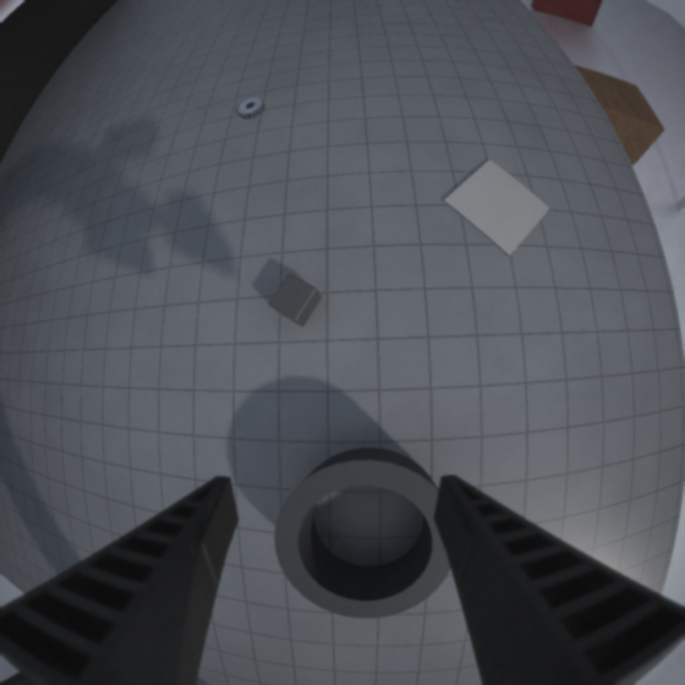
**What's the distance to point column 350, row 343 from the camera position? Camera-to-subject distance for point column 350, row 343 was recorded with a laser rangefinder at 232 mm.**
232 mm.

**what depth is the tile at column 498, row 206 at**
Around 233 mm.

